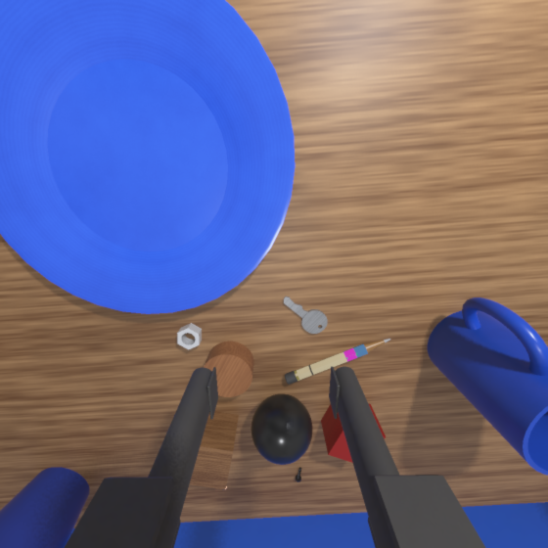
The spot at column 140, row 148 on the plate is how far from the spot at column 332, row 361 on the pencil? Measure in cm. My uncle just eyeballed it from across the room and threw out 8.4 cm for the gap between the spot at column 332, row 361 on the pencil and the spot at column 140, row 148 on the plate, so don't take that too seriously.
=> 24cm
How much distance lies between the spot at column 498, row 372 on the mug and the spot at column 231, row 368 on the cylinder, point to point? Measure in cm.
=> 19.9cm
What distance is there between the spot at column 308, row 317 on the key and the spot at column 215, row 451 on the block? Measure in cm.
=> 14.6cm
